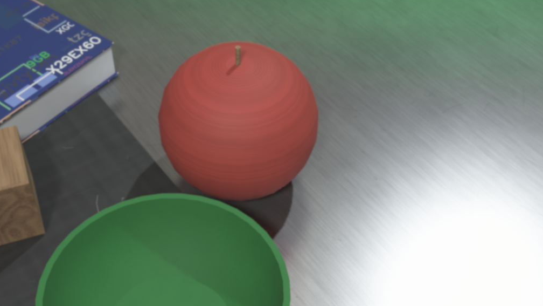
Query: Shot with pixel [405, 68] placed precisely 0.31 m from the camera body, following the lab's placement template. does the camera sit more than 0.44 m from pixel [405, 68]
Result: No
